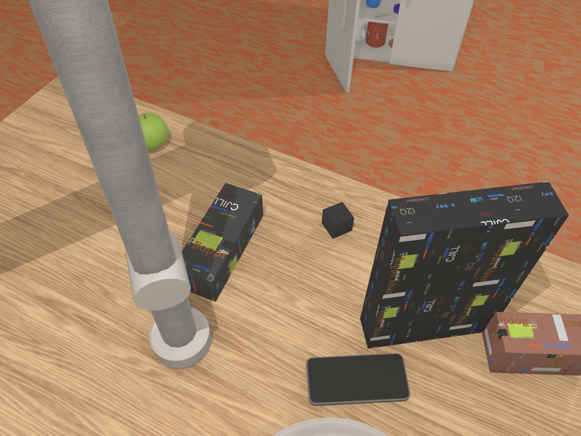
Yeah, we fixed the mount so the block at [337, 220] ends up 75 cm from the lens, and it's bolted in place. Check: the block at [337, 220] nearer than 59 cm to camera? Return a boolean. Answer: false
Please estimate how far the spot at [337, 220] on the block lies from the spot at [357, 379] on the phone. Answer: about 22.1 cm
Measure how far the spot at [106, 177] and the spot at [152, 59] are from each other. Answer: about 180.3 cm
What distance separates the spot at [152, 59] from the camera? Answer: about 206.1 cm
